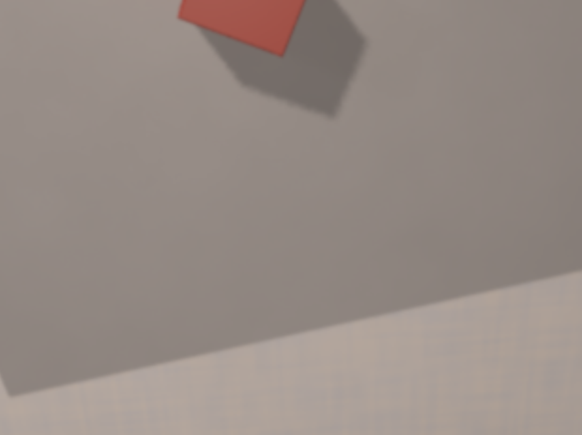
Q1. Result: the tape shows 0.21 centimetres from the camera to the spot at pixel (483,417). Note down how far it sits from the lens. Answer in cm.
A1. It looks closer to 30 centimetres, so I'd double-check that 0.21 centimetres.

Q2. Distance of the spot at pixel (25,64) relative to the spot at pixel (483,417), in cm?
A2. About 22 centimetres

